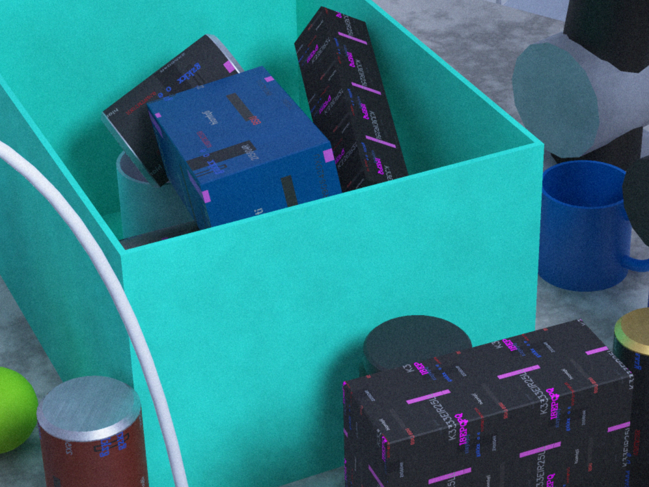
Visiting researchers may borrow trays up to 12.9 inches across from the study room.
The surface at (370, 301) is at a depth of 47.2 inches.
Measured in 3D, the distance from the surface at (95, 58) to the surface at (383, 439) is 24 inches.
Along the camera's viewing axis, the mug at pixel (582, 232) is 55.5 inches out.
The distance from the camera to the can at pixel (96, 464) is 43.9 inches.
